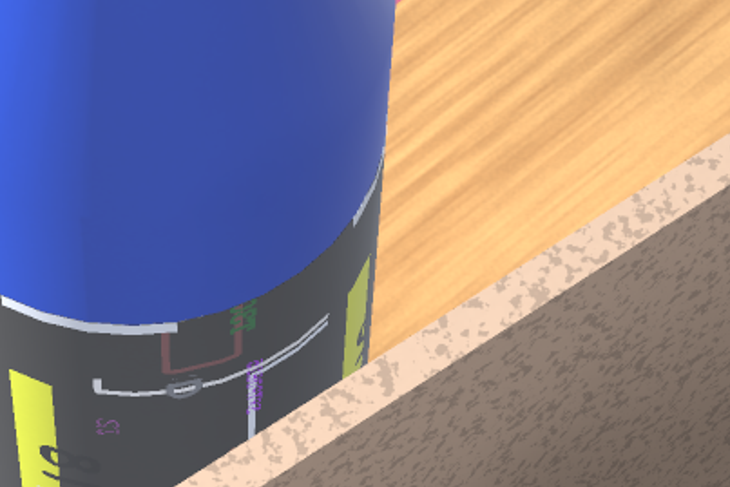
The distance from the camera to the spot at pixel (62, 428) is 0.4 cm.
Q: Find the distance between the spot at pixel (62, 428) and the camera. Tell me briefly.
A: It looks closer to 39.3 cm, so I'd double-check that 0.4 cm.
